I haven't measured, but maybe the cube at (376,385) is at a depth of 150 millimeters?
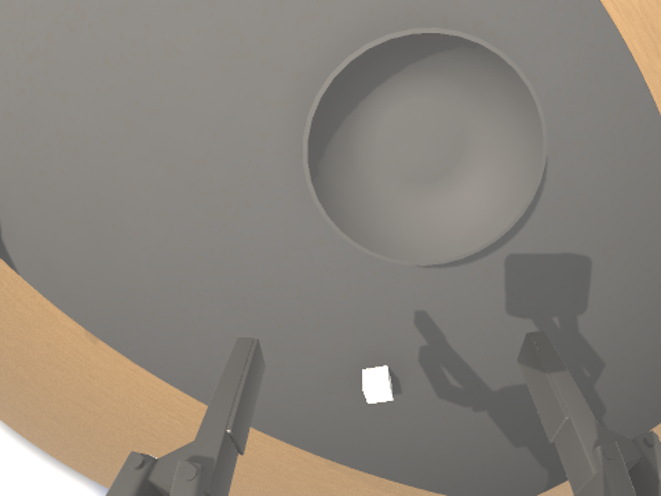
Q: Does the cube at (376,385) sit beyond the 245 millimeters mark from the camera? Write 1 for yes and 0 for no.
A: 1
